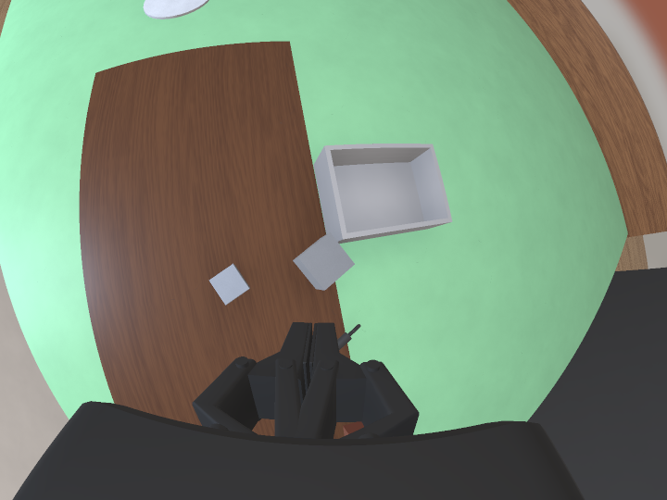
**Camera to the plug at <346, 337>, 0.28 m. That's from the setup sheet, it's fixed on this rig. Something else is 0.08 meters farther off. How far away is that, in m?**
0.36 meters

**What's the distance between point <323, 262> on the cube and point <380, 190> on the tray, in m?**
~0.119 meters

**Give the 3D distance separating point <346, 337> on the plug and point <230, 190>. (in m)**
~0.19 meters

